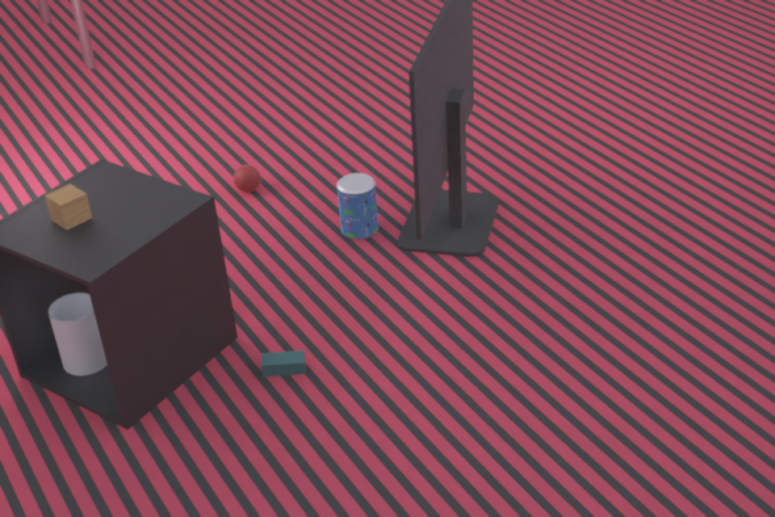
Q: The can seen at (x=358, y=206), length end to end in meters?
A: Roughly 0.12 m.
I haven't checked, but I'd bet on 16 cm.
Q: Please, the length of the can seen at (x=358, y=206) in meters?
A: 0.12 m.
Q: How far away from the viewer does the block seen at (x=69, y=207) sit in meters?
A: 1.71 m or so.
